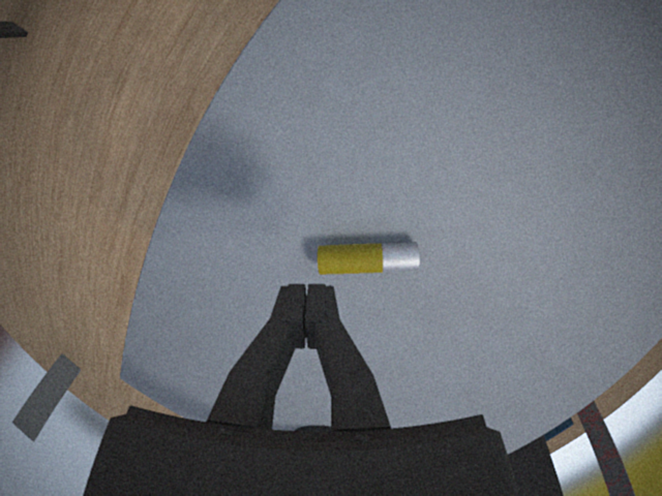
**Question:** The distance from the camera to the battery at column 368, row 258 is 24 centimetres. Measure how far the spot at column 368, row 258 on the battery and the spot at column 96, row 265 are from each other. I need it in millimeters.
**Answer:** 2176

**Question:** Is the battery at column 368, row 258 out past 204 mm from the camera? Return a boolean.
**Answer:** True

